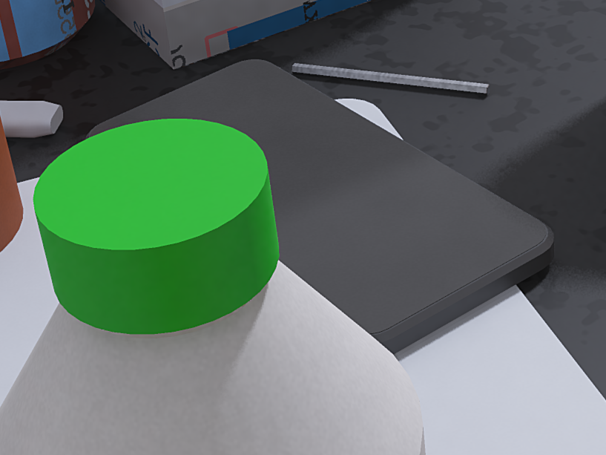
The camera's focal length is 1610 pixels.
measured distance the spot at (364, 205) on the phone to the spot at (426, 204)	17 millimetres
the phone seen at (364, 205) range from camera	437 millimetres
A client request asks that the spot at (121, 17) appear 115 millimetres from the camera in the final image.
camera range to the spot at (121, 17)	561 millimetres
